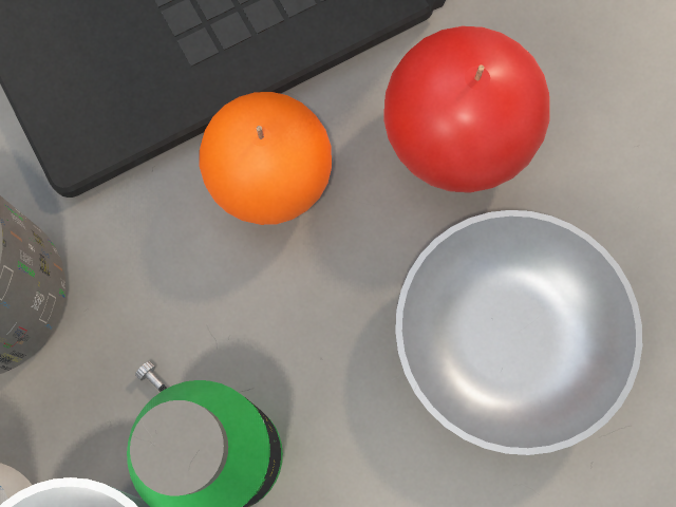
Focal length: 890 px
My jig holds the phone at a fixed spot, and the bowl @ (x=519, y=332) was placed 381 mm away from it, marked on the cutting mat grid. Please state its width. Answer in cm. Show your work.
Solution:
Distance from the camera ≈ 38.1 cm, as given
Opposite edges: (395, 332), (641, 332)
Size in pixels = 641 − 395 = 246 px
Physical size = distance from the camera × size in pixels ÷ focal length = 38.1 × 246 ÷ 890 = 10.5 cm
